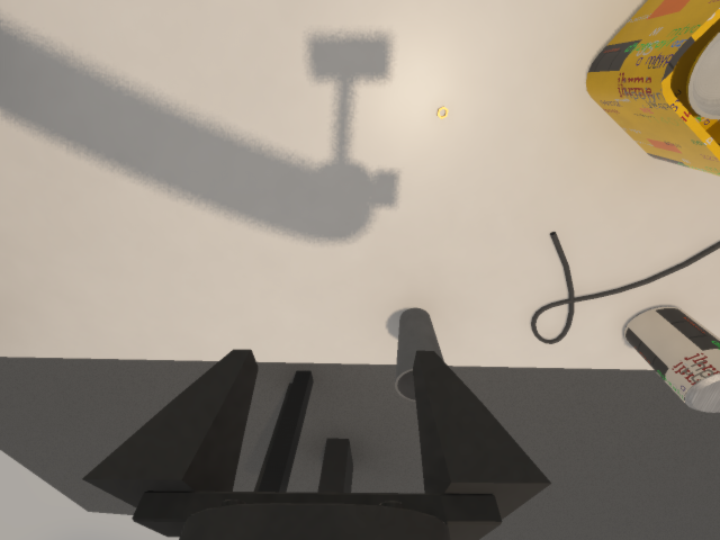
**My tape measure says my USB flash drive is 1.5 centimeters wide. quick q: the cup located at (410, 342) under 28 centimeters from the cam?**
No

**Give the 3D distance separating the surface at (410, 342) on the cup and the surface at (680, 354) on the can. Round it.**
31 centimeters

